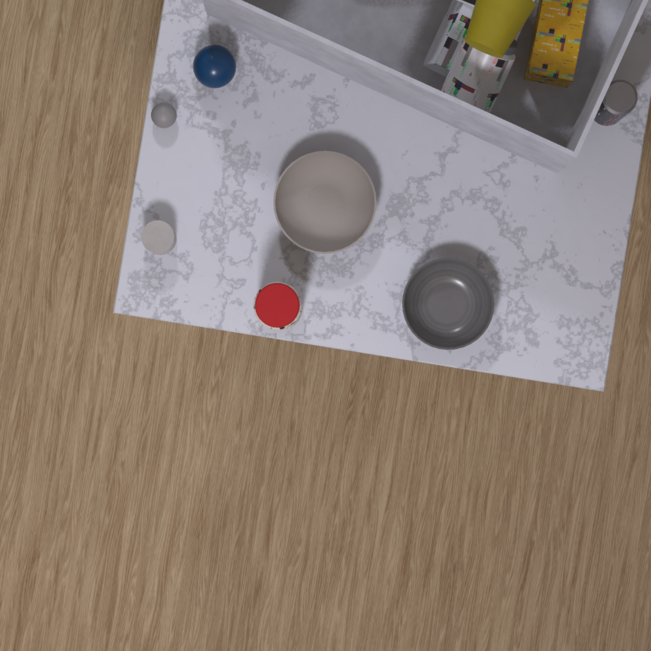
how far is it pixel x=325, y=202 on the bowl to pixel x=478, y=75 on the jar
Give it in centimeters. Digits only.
32

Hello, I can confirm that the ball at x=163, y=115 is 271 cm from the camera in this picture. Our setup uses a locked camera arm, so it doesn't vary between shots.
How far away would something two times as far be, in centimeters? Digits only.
542

